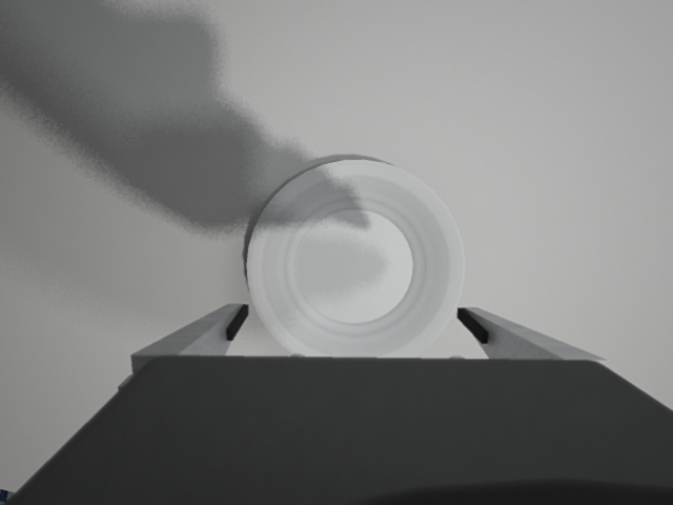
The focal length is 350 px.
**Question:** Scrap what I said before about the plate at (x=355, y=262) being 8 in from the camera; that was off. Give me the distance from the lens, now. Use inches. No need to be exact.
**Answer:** ~9 in.

